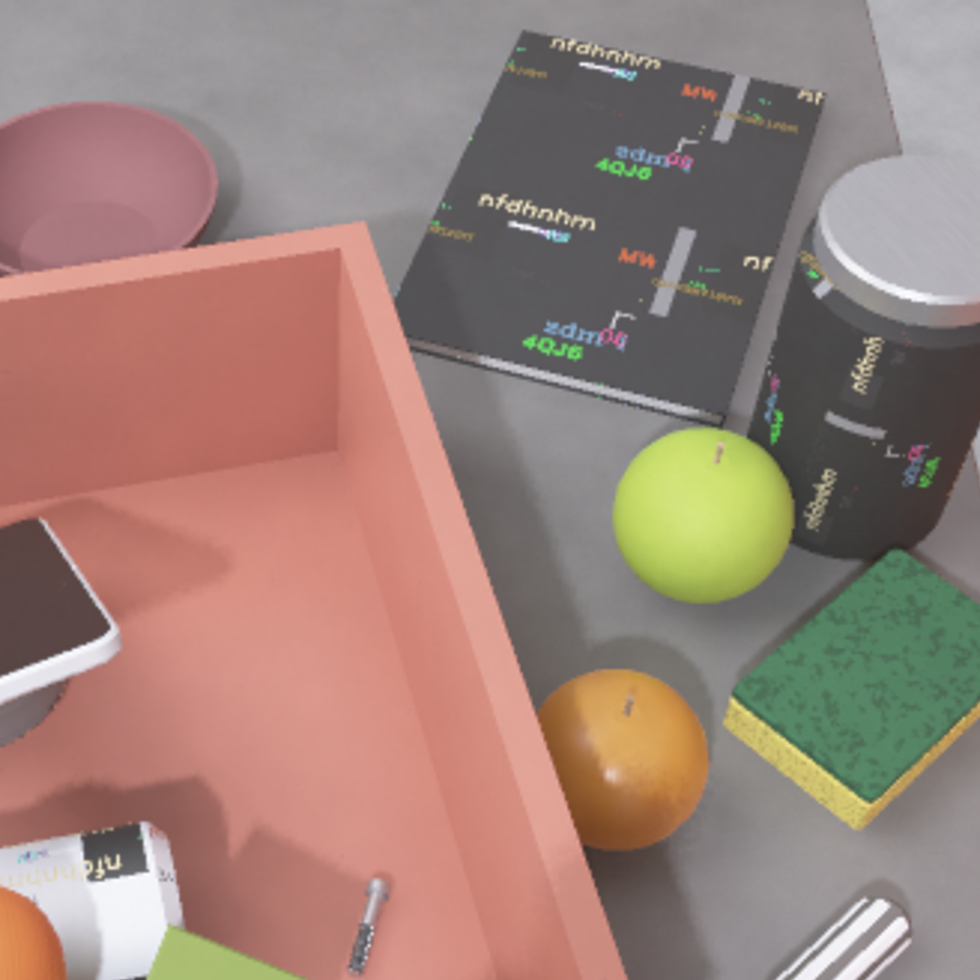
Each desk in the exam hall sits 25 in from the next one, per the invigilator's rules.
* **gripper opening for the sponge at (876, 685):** 2.8 in.
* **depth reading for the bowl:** 35.3 in.
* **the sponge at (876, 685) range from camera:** 27.4 in.
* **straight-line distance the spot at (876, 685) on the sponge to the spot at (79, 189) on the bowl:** 17.7 in.
